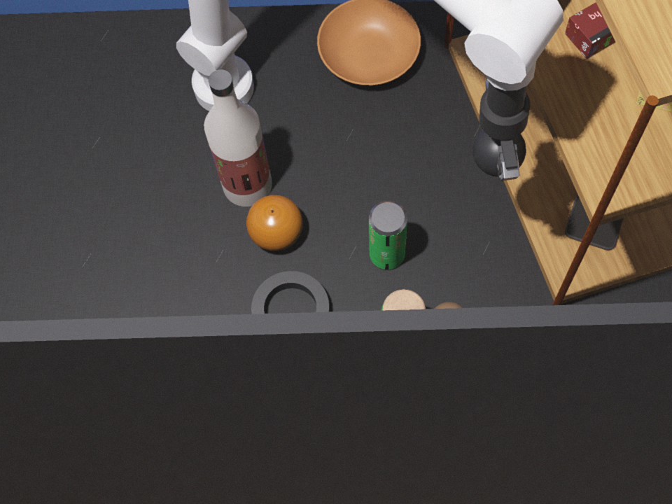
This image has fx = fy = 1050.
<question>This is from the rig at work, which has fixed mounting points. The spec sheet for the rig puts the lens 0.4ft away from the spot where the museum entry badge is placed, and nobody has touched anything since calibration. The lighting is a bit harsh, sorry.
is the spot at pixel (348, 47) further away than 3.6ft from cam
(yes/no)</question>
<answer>Yes.</answer>
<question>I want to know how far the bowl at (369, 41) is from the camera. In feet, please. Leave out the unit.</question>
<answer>5.6</answer>
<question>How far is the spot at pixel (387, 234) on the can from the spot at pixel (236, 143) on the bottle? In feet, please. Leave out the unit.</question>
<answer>0.8</answer>
